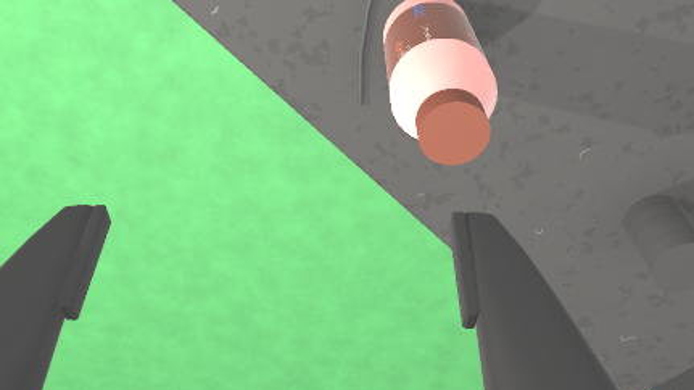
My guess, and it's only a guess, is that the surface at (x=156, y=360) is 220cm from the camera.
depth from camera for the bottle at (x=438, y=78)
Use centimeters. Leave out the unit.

28

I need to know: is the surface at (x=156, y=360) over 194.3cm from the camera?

nope

